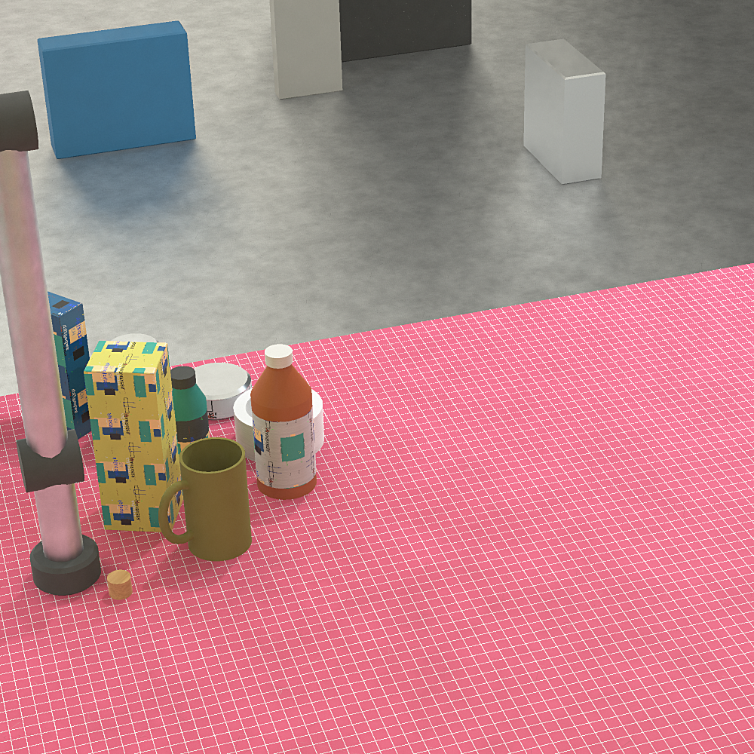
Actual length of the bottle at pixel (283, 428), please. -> 0.18 m end to end.
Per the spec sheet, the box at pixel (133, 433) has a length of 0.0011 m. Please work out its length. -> That 0.0011 m doesn't fit this picture. I'd estimate 0.21 m.
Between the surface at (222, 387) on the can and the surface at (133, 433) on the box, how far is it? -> Close to 0.27 m.
